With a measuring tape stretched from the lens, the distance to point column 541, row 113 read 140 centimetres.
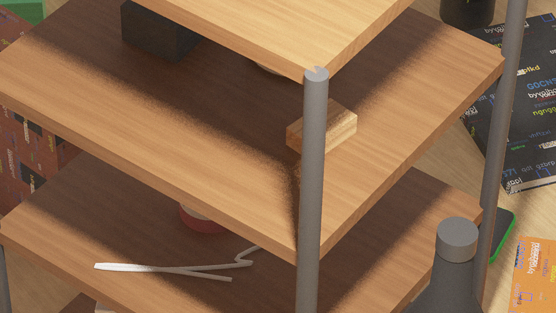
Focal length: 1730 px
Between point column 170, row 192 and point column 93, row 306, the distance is 30 centimetres.
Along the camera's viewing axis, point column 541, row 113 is 140 centimetres out.
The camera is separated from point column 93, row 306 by 124 centimetres.
